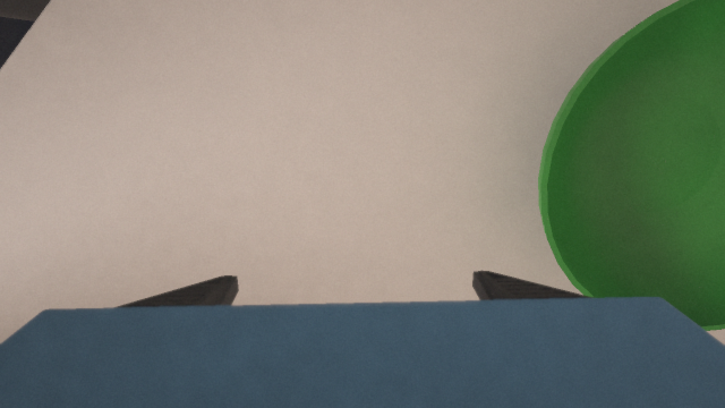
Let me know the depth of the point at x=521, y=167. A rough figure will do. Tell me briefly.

About 0.26 metres.

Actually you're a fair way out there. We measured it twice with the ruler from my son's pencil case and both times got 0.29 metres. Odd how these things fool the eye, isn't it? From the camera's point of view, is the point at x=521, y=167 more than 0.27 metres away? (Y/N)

Y

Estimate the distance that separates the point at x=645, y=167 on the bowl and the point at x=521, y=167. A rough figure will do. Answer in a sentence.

I get 0.08 metres.

